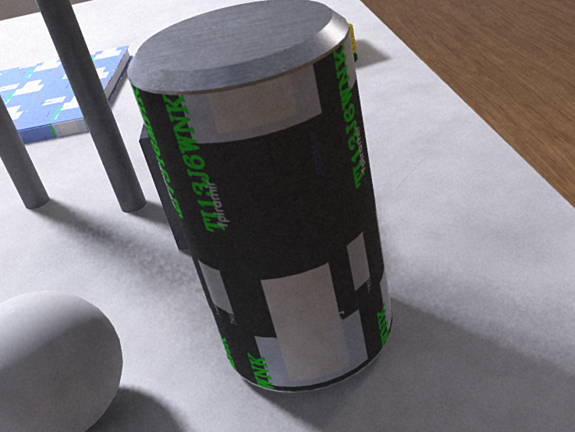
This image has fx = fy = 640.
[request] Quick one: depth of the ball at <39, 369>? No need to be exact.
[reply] 20 centimetres
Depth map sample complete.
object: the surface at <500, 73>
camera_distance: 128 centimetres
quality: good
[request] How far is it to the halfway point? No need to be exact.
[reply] 64 centimetres
